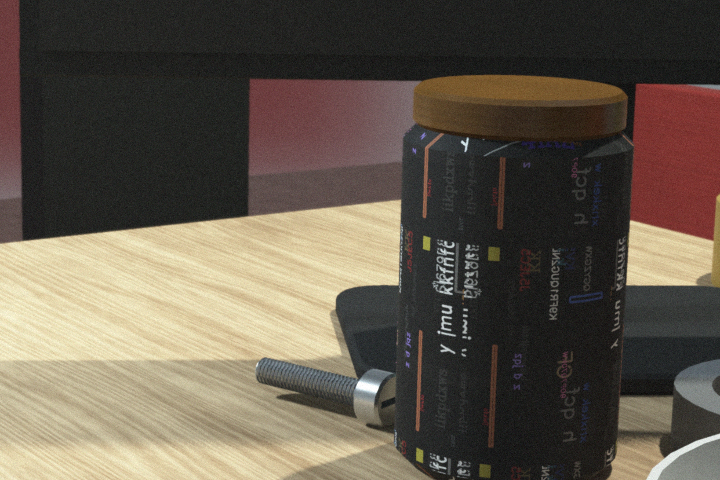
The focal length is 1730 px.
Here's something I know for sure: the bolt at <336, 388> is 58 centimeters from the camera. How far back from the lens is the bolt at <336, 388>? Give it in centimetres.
58 centimeters
